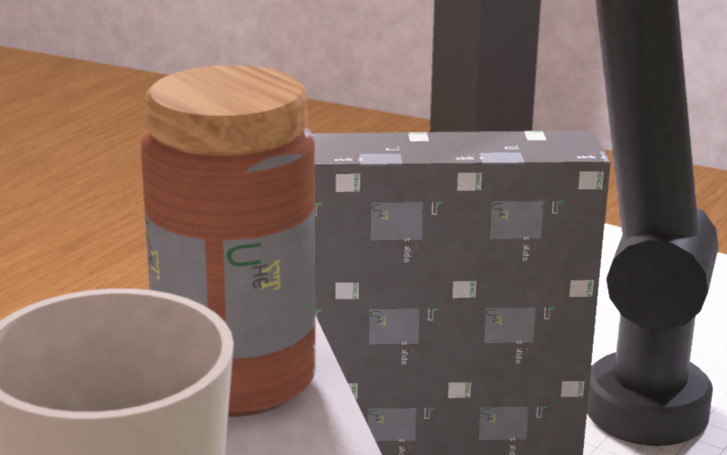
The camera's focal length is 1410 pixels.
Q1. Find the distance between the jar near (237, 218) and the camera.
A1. 0.501 meters

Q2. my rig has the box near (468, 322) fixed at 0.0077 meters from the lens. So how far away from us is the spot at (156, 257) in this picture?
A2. 0.522 meters

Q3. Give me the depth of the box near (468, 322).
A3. That 0.0077 meters doesn't fit this picture. I'd estimate 0.877 meters.

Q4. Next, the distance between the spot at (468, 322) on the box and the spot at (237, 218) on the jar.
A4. 0.397 meters

